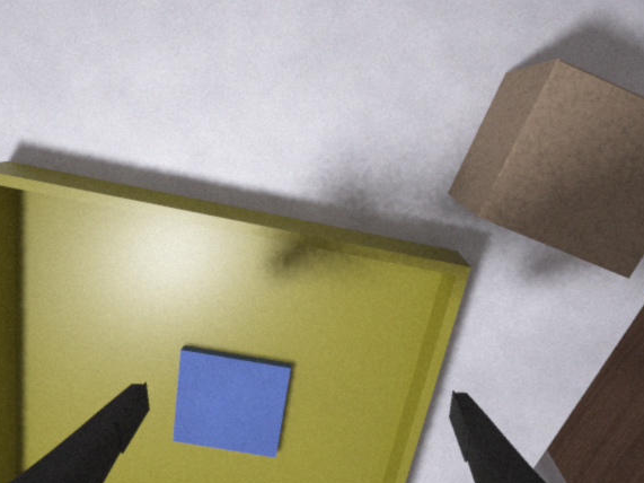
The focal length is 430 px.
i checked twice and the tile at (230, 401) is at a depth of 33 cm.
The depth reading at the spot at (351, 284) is 30.5 cm.
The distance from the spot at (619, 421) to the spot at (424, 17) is 215.8 cm.
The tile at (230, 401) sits 33 cm from the camera.
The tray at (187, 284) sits 31.2 cm from the camera.
